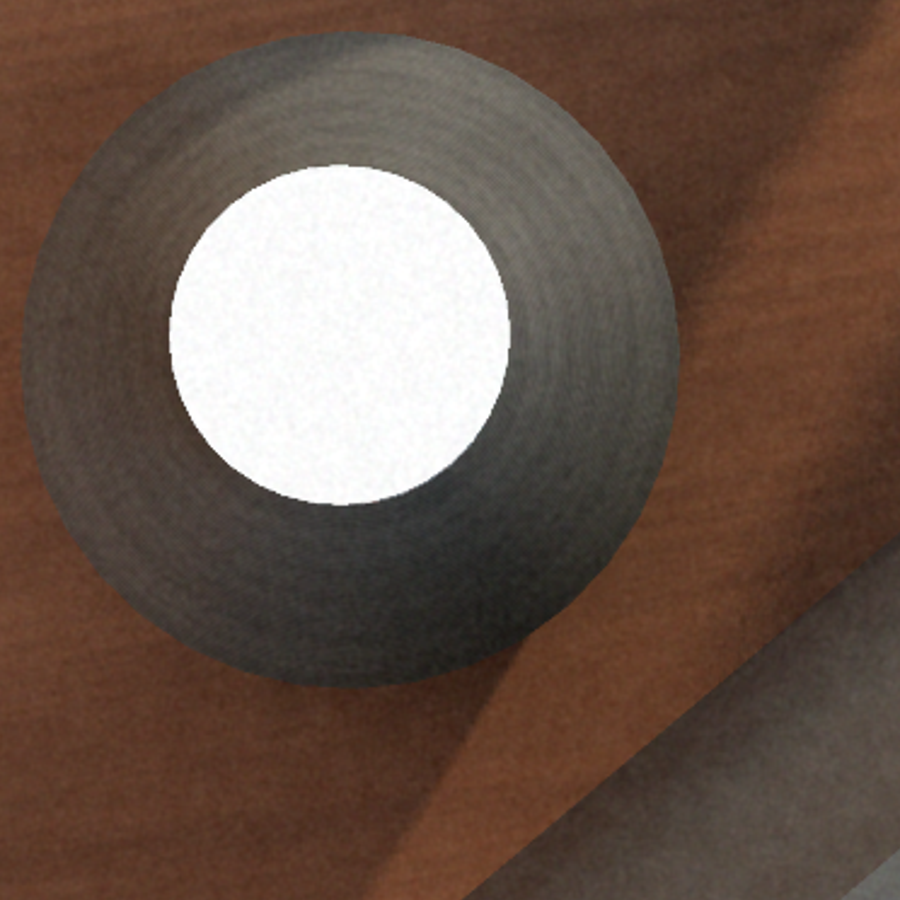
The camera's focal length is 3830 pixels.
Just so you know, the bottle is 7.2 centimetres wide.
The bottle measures 7.2 centimetres across.
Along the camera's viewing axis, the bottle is 37.7 centimetres out.
